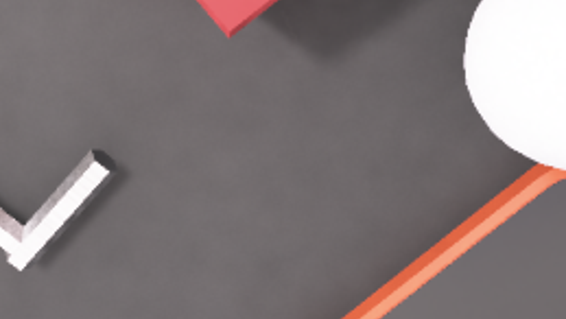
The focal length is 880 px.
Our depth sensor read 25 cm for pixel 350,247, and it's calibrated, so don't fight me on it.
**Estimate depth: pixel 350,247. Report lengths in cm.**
25 cm

